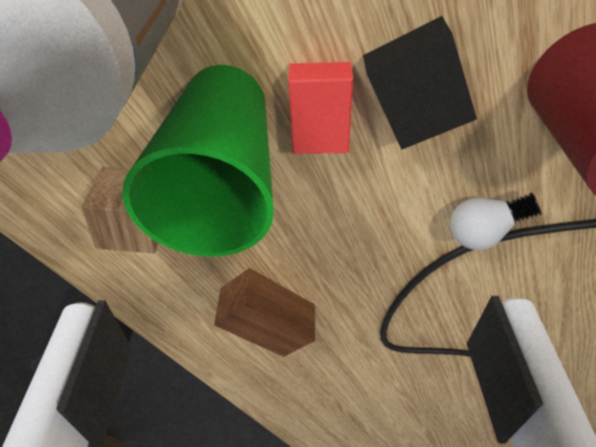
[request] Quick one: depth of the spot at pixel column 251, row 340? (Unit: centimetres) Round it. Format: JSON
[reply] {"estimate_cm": 38}
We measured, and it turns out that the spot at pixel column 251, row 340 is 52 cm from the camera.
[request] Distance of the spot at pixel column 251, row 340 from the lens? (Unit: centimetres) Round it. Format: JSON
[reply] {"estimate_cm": 52}
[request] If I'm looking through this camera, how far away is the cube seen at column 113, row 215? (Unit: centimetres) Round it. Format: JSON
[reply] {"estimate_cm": 37}
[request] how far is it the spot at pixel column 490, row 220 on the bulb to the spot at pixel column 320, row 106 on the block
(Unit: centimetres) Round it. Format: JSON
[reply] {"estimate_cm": 19}
